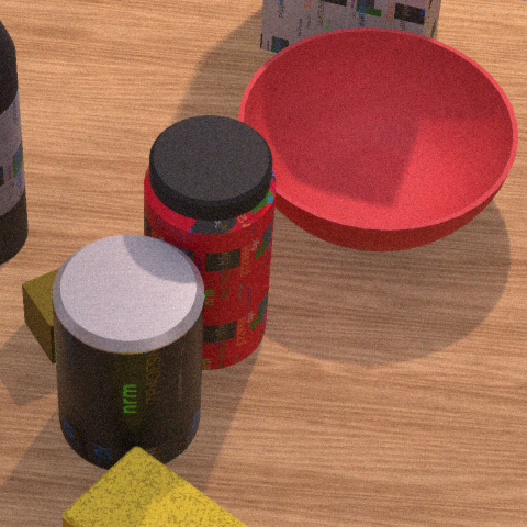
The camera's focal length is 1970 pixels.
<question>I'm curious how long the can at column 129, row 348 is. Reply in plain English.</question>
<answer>It's 11.1 cm long.</answer>
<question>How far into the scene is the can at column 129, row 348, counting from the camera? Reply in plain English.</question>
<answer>Close to 93.2 cm.</answer>
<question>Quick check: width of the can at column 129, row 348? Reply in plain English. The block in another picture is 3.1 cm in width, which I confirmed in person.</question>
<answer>Something like 7.2 cm.</answer>
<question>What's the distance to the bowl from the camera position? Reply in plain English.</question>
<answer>It's 116.7 cm away.</answer>
